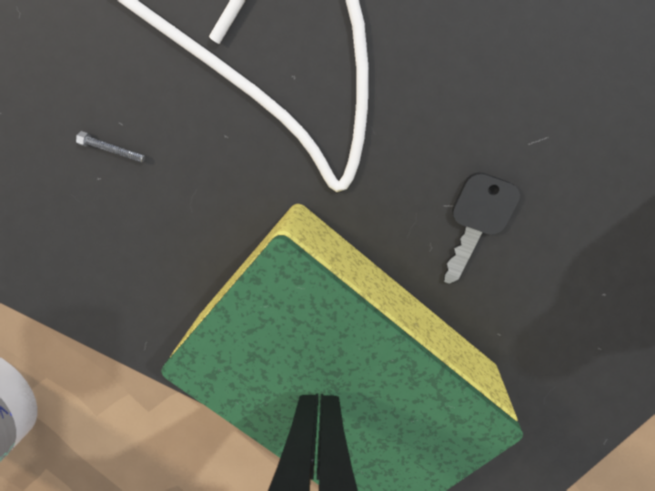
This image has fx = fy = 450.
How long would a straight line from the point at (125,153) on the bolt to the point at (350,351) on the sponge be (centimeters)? About 11.3 centimetres.
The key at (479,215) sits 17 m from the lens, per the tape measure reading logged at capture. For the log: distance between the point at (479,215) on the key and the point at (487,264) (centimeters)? About 2.2 centimetres.
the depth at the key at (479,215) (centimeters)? I think there's been a mix-up: it looks like 16.8 centimetres, not 17 m.
